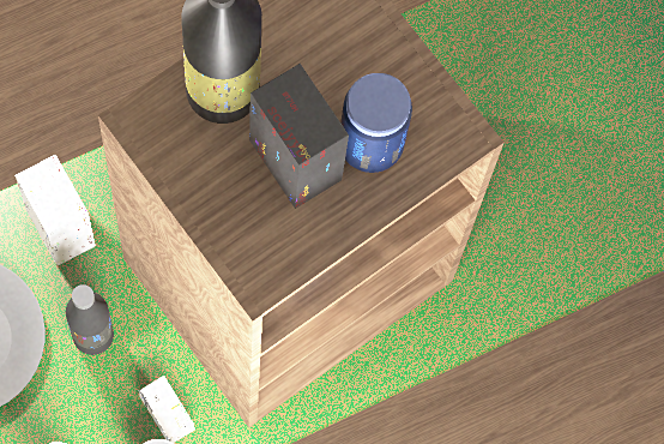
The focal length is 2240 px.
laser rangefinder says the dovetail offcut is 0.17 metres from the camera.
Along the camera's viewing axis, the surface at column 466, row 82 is 3.37 metres out.
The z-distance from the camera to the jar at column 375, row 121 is 2.51 metres.
